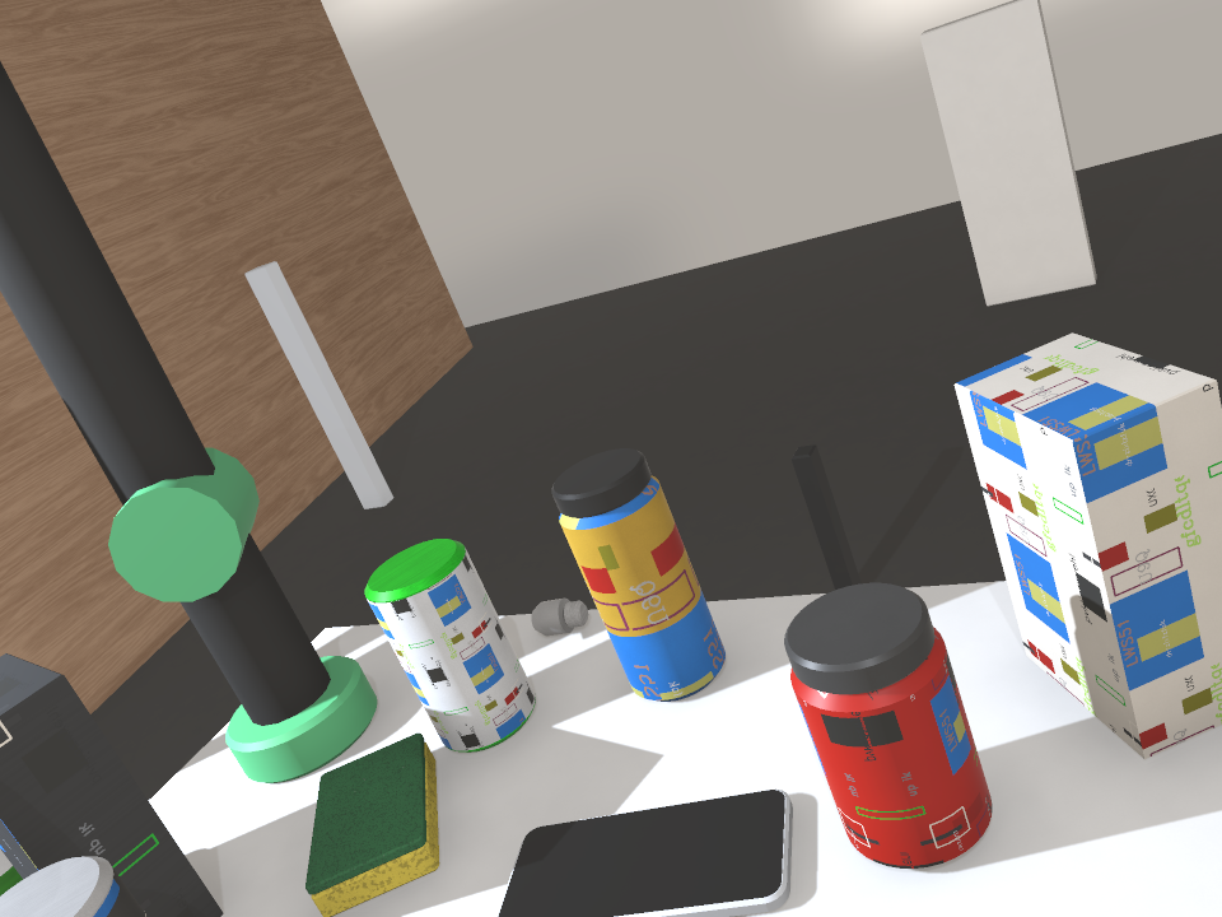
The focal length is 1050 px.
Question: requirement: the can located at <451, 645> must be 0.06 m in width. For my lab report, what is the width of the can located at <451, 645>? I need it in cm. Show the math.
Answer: Depth ~ 63.9 cm
Endpoints: (405, 670), (501, 622)
Apparent size = sqrt((501 - 405)**2 + (670 - 622)**2) = 107 px
Actual size = depth * apparent size / focal length = 63.9 * 107 / 1050 = 6.5 cm
